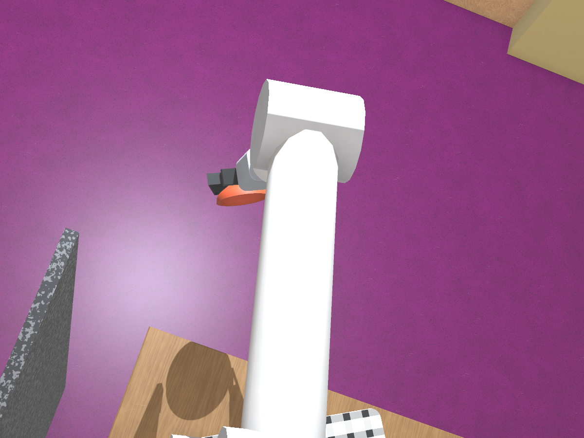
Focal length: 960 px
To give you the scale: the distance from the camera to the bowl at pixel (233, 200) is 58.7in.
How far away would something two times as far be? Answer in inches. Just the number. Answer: 117.4
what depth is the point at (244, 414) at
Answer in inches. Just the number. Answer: 36.6
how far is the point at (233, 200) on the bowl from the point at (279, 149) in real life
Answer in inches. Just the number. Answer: 15
